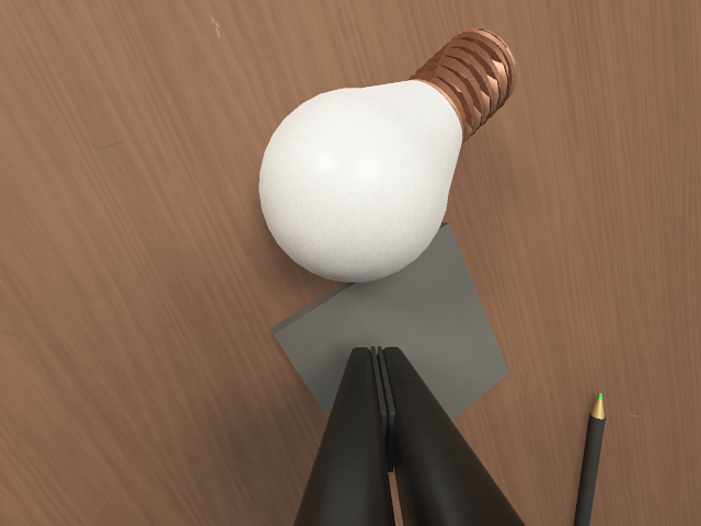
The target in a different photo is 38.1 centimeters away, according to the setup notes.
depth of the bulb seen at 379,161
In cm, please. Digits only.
7.3
